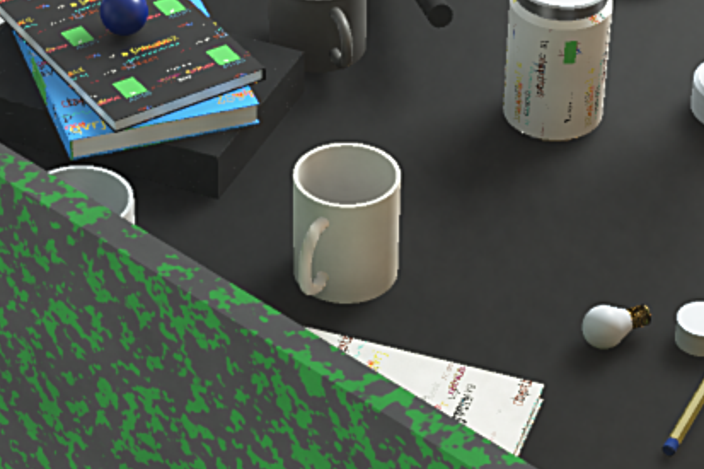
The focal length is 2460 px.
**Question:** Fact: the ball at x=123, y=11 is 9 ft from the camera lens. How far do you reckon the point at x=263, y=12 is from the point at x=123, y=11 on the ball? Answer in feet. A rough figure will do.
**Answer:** about 1 ft

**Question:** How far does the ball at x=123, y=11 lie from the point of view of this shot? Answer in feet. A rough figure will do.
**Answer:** 9 ft

